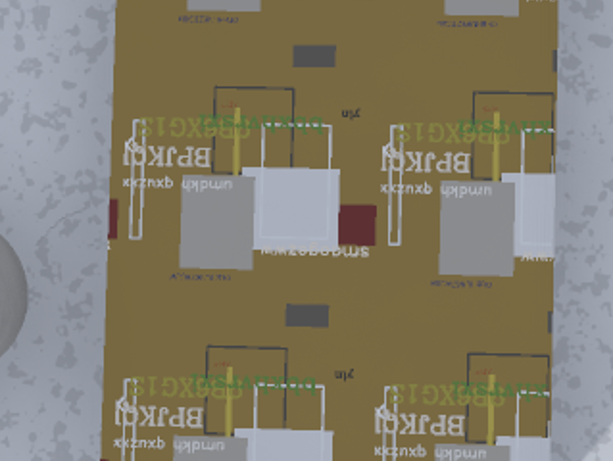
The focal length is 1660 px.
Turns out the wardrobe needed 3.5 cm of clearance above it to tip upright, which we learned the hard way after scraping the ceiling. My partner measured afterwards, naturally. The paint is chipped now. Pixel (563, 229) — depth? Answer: around 56.9 cm
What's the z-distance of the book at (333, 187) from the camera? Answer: around 55 cm
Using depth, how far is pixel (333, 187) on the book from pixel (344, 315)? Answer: around 4.3 cm
